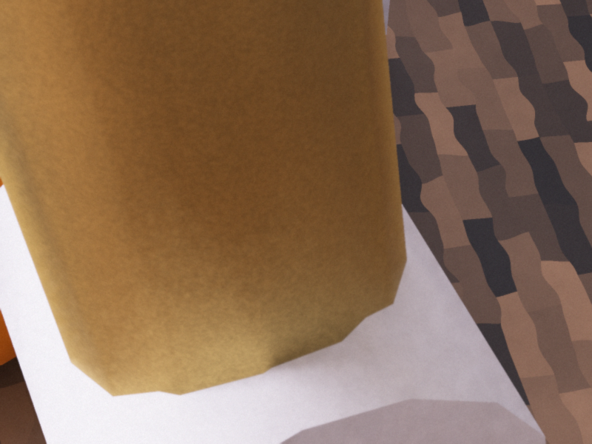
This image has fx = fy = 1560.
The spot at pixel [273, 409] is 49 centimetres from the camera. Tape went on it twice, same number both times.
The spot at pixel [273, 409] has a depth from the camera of 49 centimetres.
